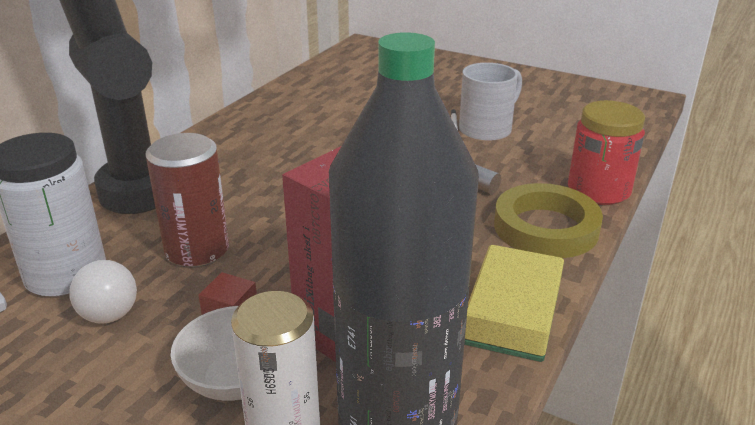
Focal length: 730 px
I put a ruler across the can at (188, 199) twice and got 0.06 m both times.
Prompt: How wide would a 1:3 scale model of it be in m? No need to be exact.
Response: 0.02

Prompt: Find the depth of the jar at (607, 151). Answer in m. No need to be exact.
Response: 0.74

